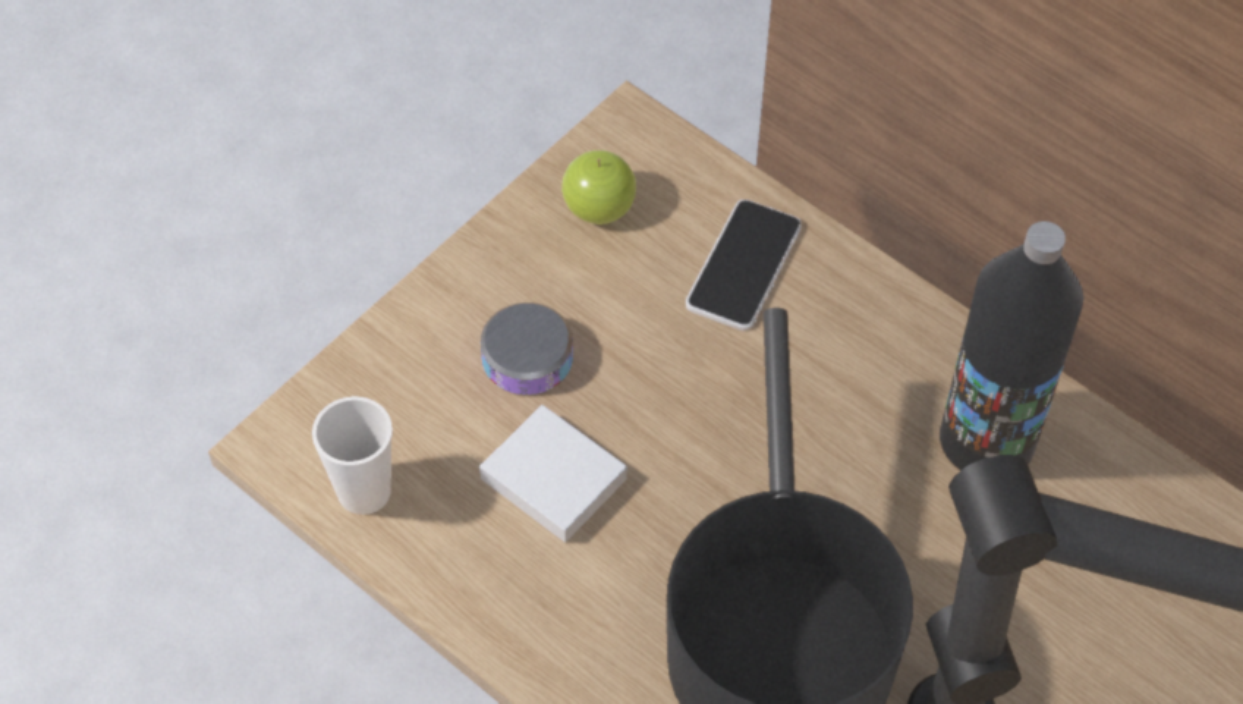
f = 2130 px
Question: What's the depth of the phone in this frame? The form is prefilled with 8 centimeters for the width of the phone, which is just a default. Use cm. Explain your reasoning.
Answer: Actual span ~ 6.7 cm
Edge pixels: (713, 248), (774, 279)
Span in the image = sqrt((774 - 713)**2 + (279 - 248)**2) = 68 px
Distance from the camera = focal length * actual span / span in the image = 2130 * 6.7 / 68 = 209.9 cm
